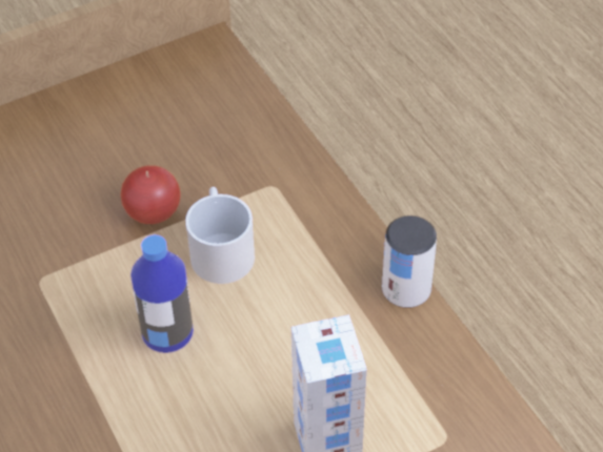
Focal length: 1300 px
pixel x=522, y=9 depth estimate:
3.1 meters.
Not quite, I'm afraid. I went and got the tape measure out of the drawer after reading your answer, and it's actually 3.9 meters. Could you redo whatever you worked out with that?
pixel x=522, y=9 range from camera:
3.9 meters.
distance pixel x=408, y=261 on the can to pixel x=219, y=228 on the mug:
0.4 meters.
